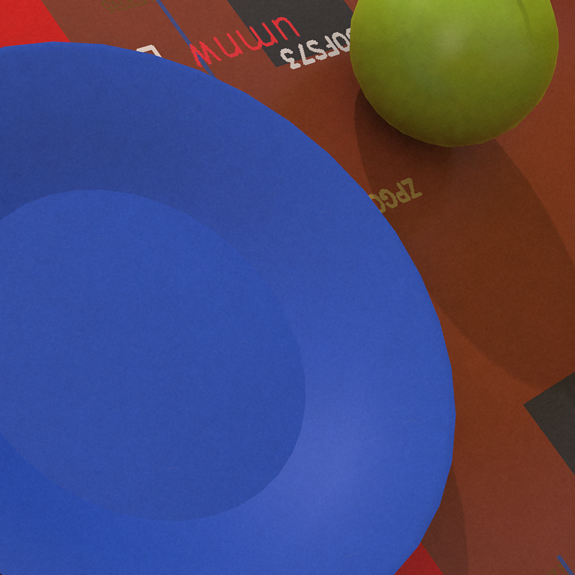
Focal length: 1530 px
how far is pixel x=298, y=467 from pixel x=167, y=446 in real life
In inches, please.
1.6 inches

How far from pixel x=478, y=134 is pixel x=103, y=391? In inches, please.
6.8 inches

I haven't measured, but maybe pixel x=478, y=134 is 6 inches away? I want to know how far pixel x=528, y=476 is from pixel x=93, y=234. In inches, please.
6.3 inches

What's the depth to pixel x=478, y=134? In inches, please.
20.7 inches

